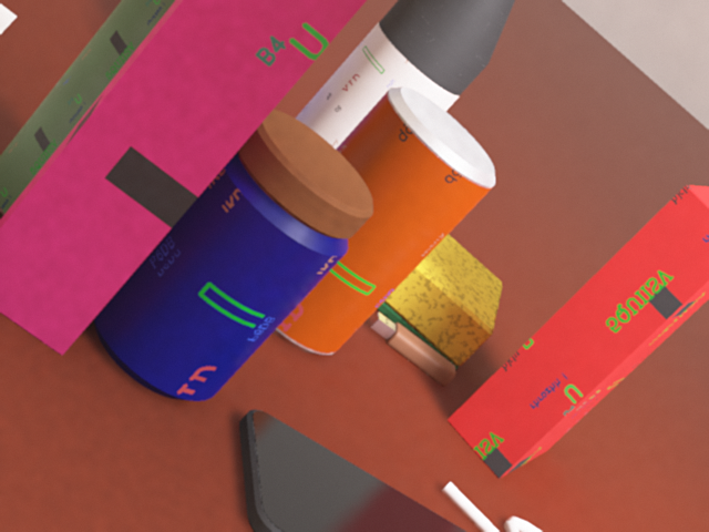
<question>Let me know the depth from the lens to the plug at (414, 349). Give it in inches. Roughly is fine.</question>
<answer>29in</answer>
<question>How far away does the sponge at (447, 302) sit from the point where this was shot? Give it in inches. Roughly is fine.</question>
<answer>29in</answer>
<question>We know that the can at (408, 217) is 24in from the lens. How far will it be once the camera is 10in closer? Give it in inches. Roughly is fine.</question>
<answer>14in</answer>
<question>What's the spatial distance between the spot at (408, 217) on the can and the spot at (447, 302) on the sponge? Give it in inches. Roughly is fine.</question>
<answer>6in</answer>
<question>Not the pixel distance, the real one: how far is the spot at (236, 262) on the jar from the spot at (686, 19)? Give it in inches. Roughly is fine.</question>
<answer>106in</answer>
